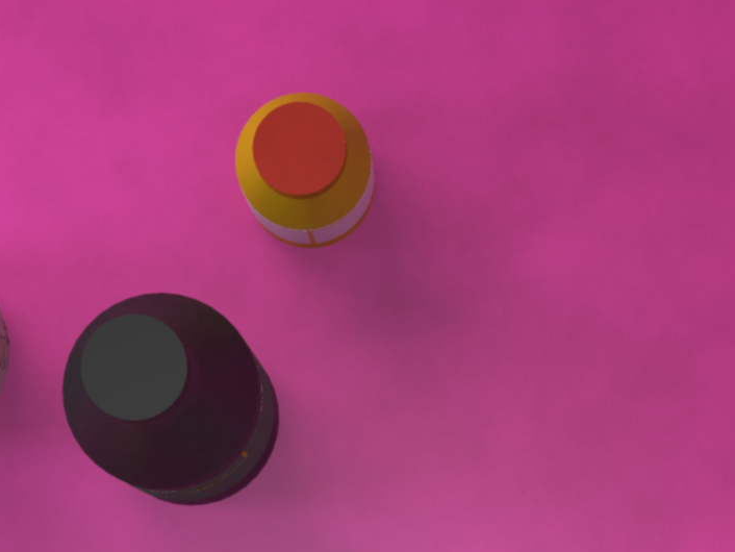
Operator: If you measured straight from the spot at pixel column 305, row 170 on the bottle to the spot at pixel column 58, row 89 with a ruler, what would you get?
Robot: 13 centimetres
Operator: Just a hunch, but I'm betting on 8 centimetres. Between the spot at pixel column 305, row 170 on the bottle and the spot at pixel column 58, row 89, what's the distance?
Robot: 13 centimetres
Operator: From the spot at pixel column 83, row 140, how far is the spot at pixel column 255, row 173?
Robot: 10 centimetres
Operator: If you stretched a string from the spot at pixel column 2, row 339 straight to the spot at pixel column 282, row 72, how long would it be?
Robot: 13 centimetres
